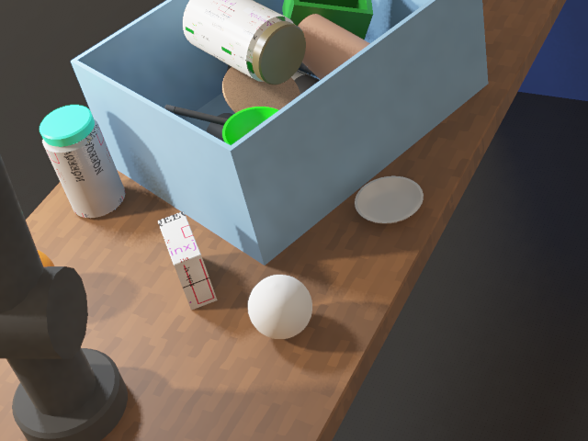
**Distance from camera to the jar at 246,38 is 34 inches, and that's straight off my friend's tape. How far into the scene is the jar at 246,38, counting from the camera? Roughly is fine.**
34 inches

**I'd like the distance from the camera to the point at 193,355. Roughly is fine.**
31 inches

